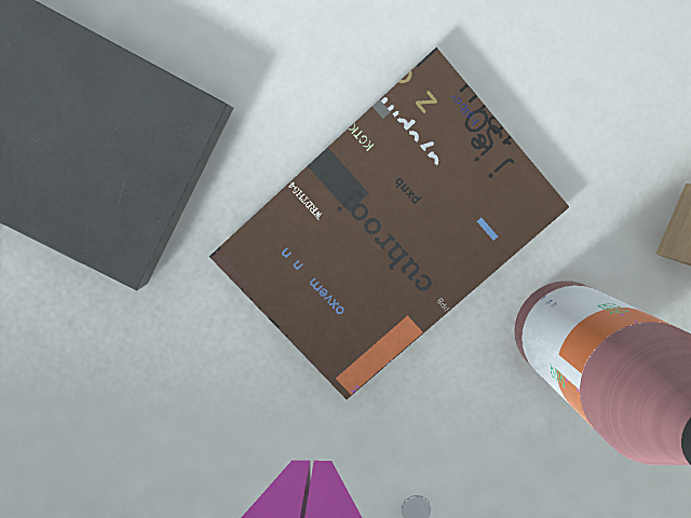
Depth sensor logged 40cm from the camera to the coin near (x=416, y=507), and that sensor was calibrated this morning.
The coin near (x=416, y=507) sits 40cm from the camera.
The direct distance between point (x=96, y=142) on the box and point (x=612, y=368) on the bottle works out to 30.2cm.
